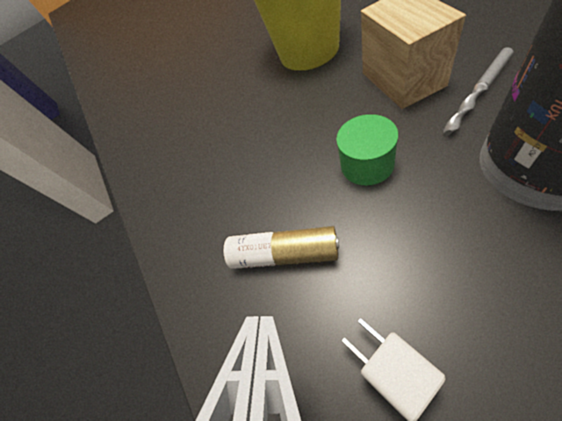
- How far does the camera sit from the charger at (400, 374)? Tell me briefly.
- It's about 0.125 metres away.
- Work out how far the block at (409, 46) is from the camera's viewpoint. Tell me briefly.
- Maybe 0.185 metres.
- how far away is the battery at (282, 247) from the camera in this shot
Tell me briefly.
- It's roughly 0.174 metres from the lens.
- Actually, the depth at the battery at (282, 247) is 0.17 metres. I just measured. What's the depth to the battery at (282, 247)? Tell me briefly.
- The answer is 0.17 metres.
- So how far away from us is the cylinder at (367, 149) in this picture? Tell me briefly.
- The camera is 0.178 metres from the cylinder at (367, 149).
